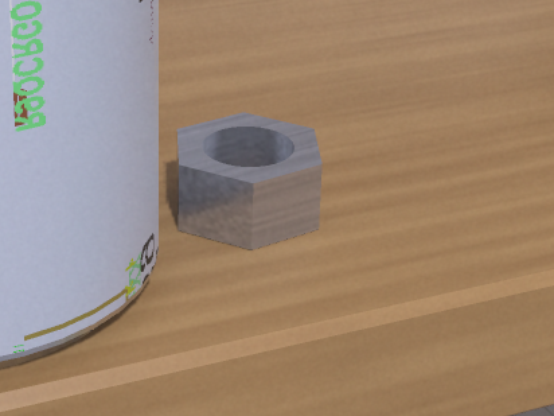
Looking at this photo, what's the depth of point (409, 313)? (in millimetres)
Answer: 274mm or so.
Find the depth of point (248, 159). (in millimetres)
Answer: Its depth is about 305mm.
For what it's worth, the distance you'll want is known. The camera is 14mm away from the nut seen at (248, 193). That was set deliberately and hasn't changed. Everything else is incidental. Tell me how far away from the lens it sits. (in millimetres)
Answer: I think there's been a mix-up: it looks like 282mm, not 14mm.
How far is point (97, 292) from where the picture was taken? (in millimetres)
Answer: Looks like 254mm.
